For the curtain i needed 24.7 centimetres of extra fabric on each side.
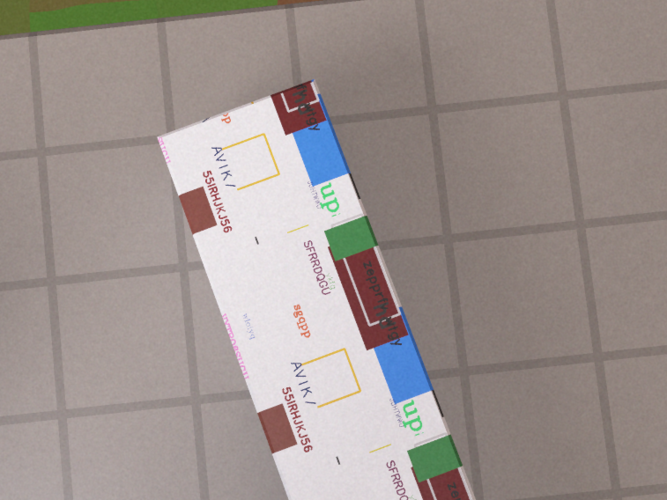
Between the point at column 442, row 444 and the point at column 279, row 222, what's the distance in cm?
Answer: 6.9 centimetres
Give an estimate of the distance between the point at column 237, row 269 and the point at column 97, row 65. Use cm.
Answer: 8.5 centimetres
